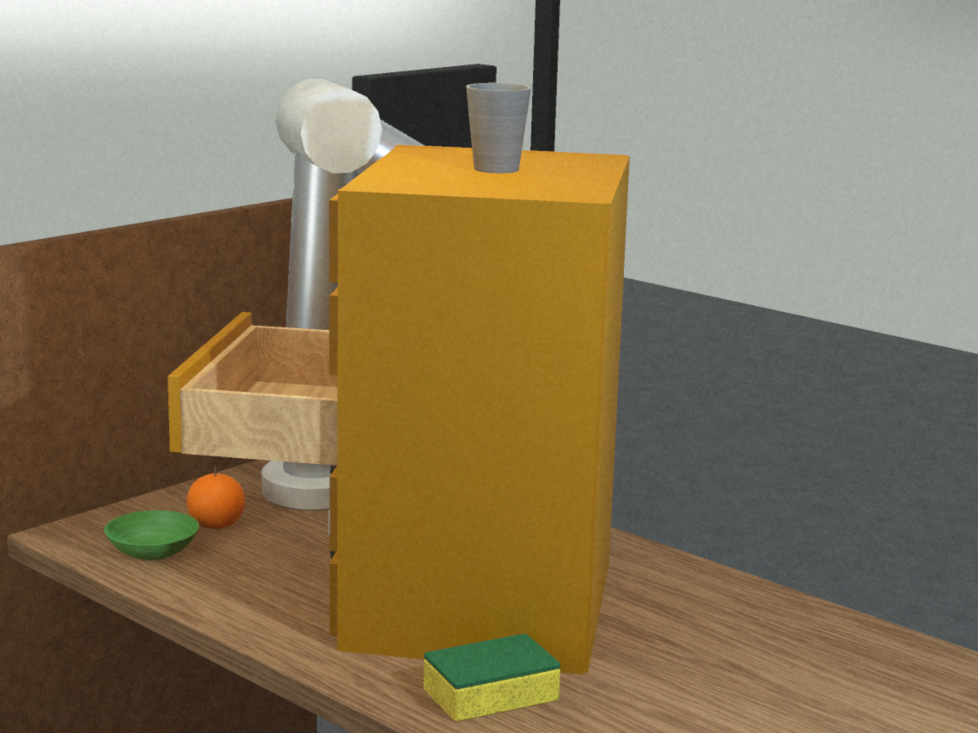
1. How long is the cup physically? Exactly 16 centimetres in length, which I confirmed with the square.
That's given as 16 centimetres.
